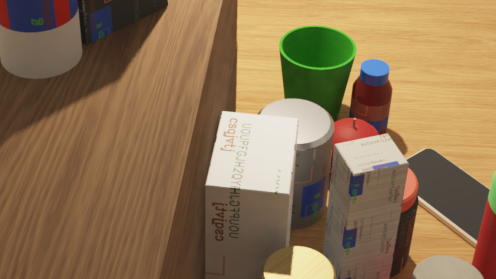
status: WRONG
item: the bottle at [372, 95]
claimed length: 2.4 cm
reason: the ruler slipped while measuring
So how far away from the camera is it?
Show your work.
True size ≈ 6.8 cm
Endpoints: (367, 122), (376, 59)
Size in pixels = sqrt((376 - 367)^2 + (122 - 59)^2) = 64 px
Focal length ≈ 950 px
Depth = focal length * true size / size in pixels = 950 * 6.8 / 64 = 100.9 cm
